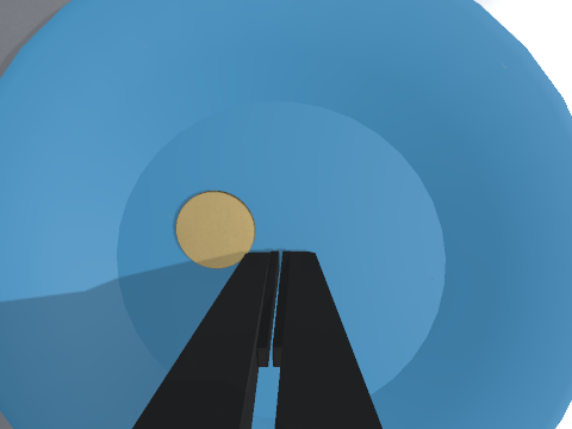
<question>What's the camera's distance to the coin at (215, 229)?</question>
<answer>5.8 inches</answer>
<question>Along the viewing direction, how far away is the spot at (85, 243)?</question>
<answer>5.9 inches</answer>
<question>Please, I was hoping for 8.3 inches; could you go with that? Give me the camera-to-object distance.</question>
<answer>5.9 inches</answer>
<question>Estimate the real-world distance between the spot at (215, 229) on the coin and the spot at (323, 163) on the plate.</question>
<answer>1.4 inches</answer>
